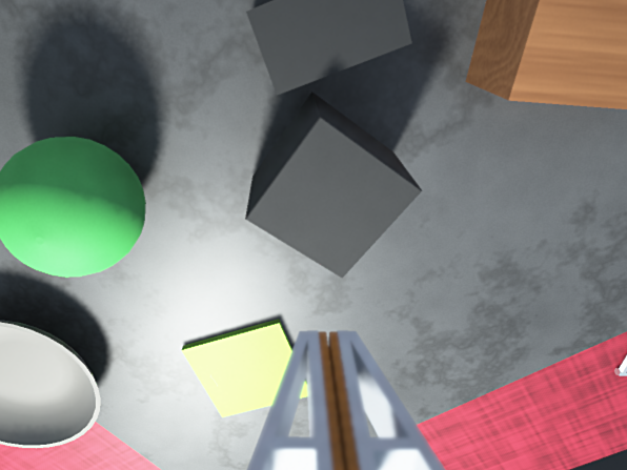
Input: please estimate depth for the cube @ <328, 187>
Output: 7.3 in
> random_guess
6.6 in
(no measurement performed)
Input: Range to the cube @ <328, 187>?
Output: 7.3 in
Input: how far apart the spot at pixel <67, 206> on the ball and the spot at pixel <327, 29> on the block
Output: 5 in
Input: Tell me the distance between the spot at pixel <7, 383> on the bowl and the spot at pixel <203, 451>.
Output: 6 in
